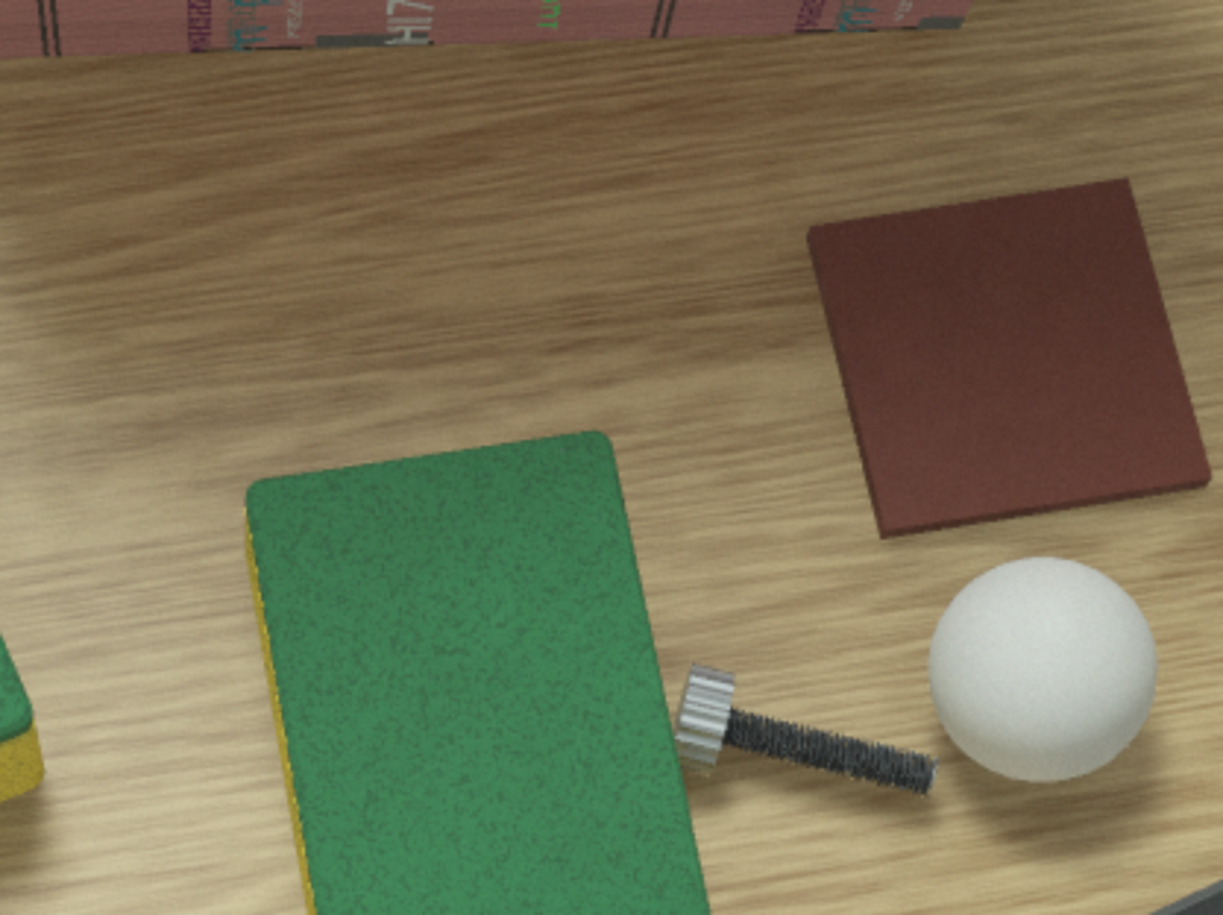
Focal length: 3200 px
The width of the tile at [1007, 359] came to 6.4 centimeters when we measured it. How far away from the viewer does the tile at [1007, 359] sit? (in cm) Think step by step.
Physical size = 6.4 cm (as stated)
Edges: (842, 383), (1169, 331)
Apparent size = √((1169 − 842)² + (383 − 331)²) = 331 px
Depth = focal length × physical size ÷ apparent size = 3200 × 6.4 ÷ 331 = 61.9 cm
